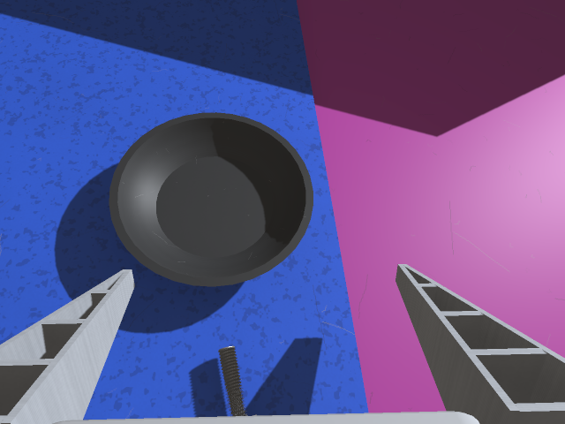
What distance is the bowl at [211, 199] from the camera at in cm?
15.9 cm
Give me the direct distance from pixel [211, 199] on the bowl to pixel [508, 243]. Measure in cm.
13.4 cm
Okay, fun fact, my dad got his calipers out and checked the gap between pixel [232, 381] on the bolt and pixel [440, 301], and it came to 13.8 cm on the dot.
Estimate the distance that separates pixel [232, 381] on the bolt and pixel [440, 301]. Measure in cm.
13.8 cm
